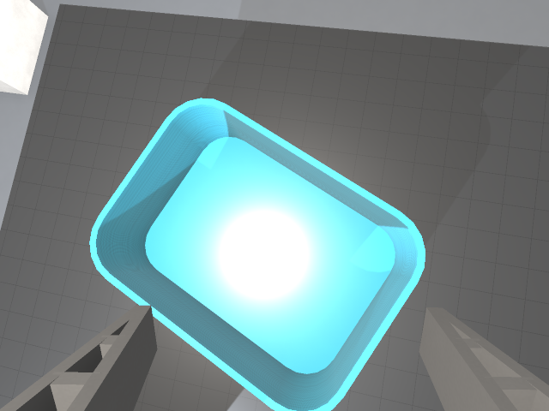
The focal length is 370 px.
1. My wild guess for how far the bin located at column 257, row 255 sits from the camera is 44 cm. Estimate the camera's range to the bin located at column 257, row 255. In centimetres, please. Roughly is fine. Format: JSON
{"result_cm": 33}
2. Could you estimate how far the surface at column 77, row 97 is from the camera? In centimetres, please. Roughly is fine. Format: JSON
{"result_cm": 38}
